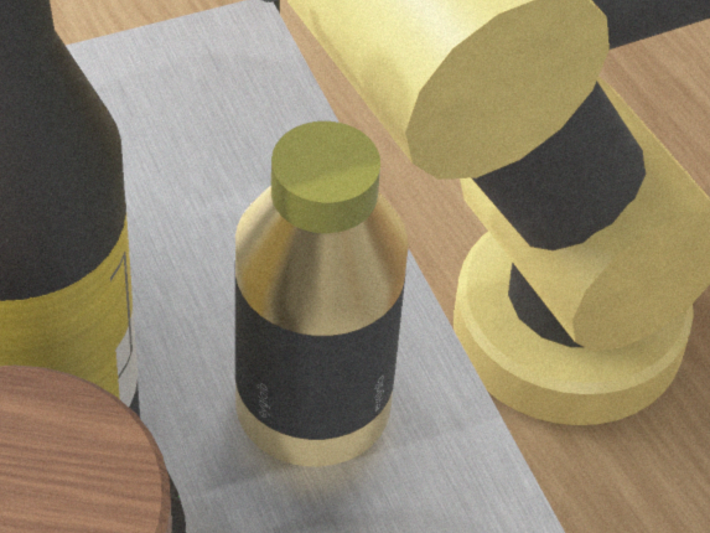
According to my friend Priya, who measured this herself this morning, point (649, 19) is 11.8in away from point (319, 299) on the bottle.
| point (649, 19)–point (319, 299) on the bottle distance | 11.8in |
